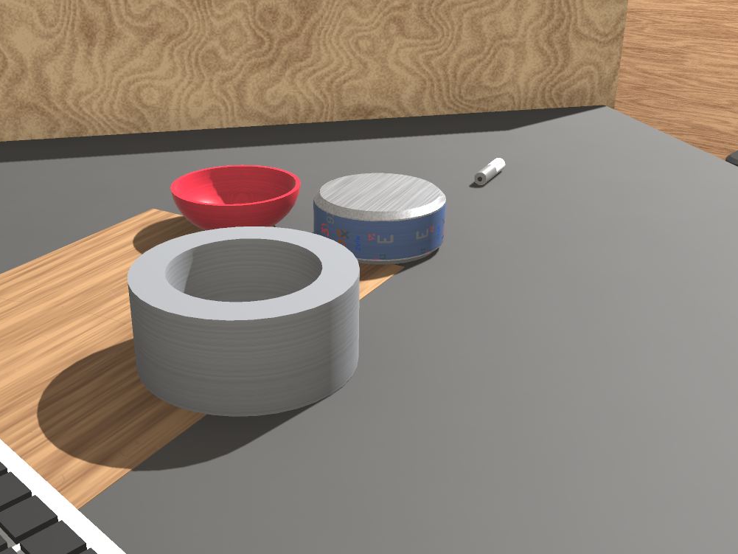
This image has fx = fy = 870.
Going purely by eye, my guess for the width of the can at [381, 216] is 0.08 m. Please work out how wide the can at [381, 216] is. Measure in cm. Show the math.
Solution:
Distance from the camera ≈ 54.4 cm
Endpoints: (313, 219), (444, 219)
Size in the image = 444 - 313 = 131 px
Real size = distance from the camera · size in the image / focal length = 54.4 · 131 / 870 = 8.2 cm
